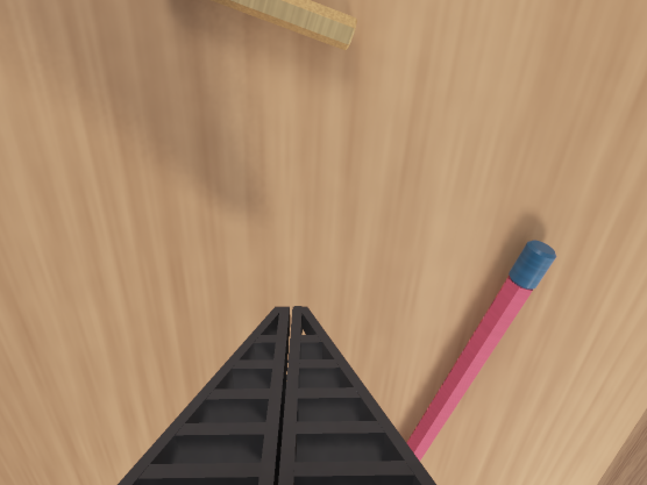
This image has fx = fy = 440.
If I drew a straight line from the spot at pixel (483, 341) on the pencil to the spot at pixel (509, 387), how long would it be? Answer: 4.2 cm.
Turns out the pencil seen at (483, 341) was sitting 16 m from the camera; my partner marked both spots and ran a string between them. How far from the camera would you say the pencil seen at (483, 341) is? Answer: That 16 m doesn't fit this picture. I'd estimate 16.4 cm.
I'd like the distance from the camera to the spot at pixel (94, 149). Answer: 13.4 cm.
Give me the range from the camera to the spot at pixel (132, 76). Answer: 12.2 cm.
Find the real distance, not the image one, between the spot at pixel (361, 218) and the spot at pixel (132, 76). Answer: 8 cm.
